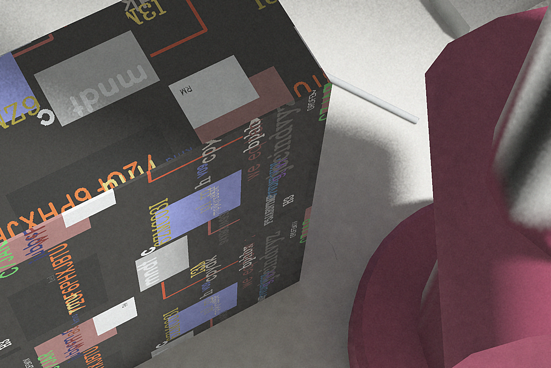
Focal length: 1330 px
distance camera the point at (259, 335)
25.3 inches

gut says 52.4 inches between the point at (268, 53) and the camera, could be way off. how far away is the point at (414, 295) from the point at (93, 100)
8.7 inches

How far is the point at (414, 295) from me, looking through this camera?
24.2 inches

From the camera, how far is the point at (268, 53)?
18.2 inches

